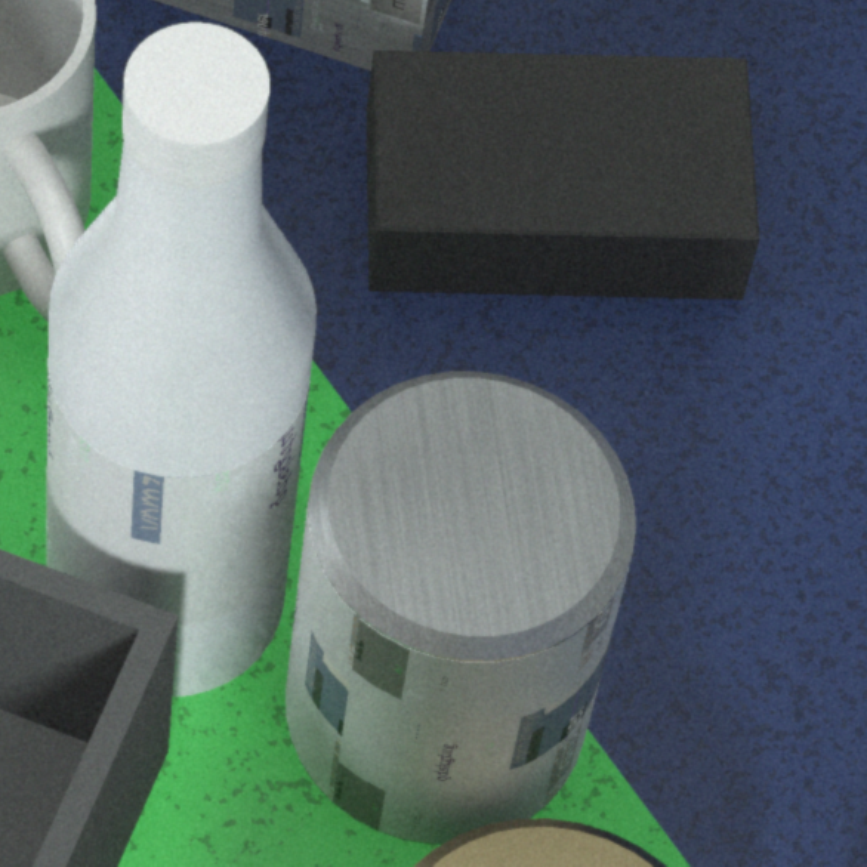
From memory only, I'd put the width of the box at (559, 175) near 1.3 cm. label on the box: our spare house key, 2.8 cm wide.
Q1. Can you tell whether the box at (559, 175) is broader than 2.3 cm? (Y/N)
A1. Y

